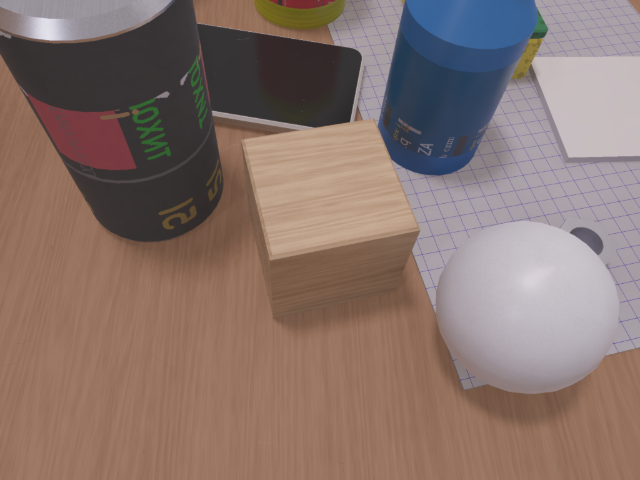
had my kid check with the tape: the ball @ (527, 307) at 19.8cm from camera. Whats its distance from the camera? 19.8cm.
